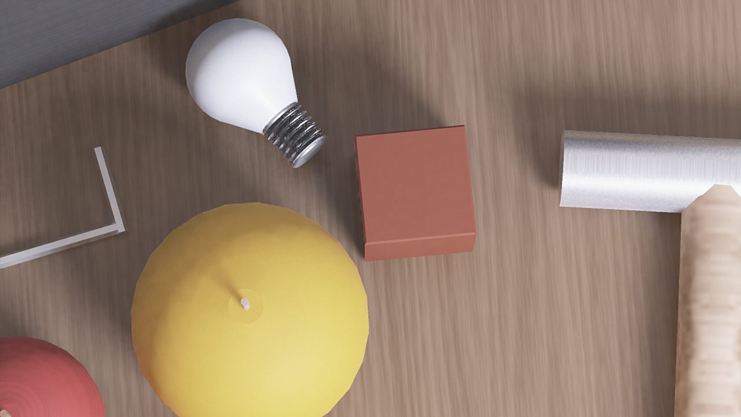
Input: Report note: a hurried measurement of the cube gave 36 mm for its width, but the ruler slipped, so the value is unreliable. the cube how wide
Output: ~39 mm
